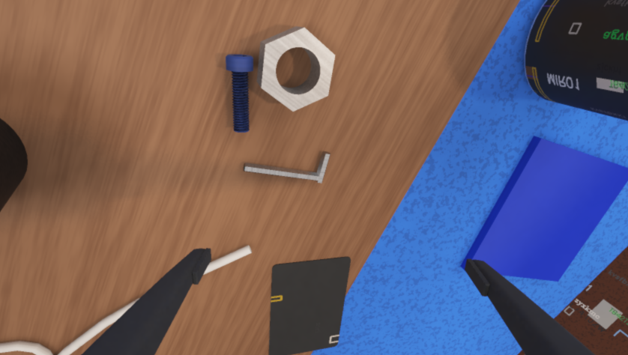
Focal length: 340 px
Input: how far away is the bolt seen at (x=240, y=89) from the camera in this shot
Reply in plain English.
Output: Maybe 15.9 centimeters.
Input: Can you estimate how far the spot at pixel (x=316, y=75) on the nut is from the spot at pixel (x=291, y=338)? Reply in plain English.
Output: They're about 18.8 centimeters apart.
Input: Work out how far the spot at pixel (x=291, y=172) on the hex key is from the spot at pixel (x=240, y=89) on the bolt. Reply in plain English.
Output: 5.4 centimeters or so.
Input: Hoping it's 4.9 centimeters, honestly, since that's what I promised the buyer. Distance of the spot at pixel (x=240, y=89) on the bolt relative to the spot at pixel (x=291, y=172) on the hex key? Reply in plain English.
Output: It comes to 5.4 centimeters.
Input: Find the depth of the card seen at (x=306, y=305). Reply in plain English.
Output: 24.1 centimeters, roughly.
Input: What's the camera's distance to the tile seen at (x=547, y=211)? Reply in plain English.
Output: The camera is 26 centimeters from the tile seen at (x=547, y=211).
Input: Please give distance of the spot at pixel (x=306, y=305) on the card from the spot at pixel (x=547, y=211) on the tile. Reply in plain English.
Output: 19.4 centimeters
